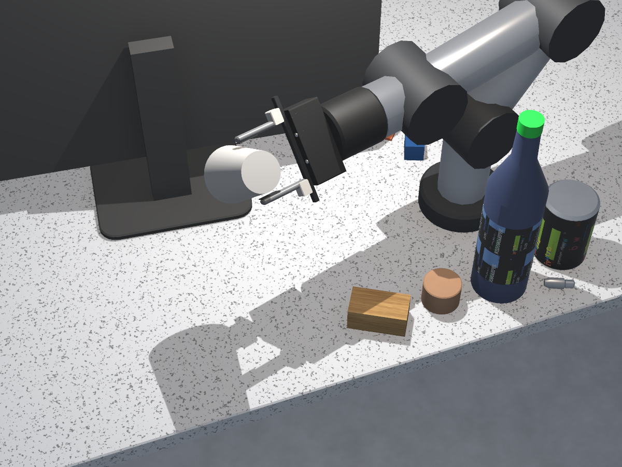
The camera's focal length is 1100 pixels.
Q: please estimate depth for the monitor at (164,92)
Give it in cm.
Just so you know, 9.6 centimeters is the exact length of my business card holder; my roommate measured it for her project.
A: Maybe 144 centimeters.
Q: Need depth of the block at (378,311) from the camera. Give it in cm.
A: Maybe 142 centimeters.
